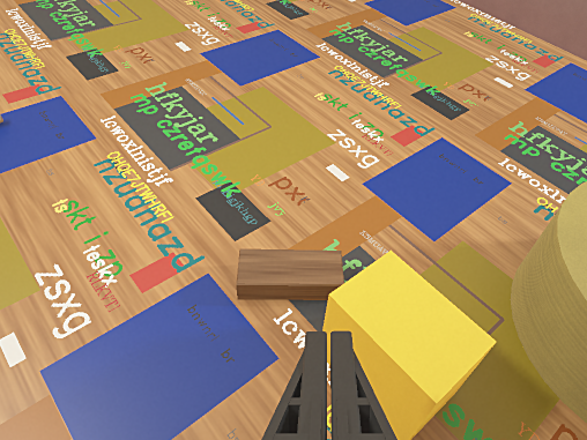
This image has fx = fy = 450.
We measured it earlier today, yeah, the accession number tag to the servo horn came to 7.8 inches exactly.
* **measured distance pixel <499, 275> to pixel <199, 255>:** 5.9 inches.
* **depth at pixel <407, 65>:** 13.9 inches.
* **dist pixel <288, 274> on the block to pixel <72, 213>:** 4.7 inches.
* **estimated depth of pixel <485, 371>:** 7.3 inches.
